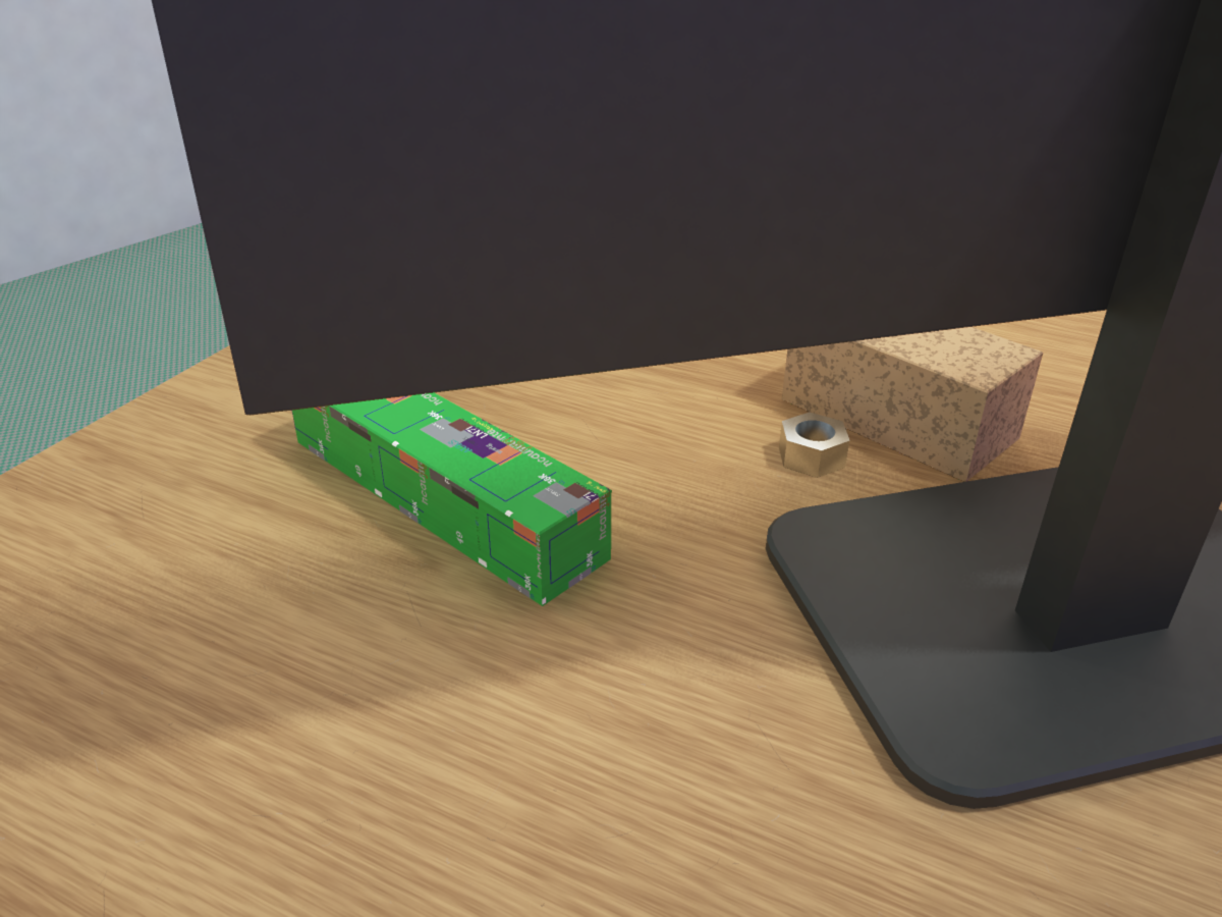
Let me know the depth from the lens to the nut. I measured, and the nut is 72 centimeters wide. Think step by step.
72 centimeters can't be right, so I'll go by the picture.
Actual size ~ 3.5 cm
Edges: (780, 439), (847, 450)
Size in pixels = sqrt((847 - 780)**2 + (450 - 439)**2) = 68 px
Focal length ~ 1020 px
Depth = focal length * actual size / size in pixels = 1020 * 3.5 / 68 = 52.5 cm
